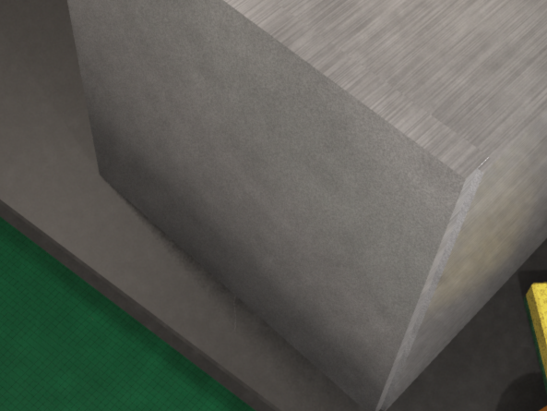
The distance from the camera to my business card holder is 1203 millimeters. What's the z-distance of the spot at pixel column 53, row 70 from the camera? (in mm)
790
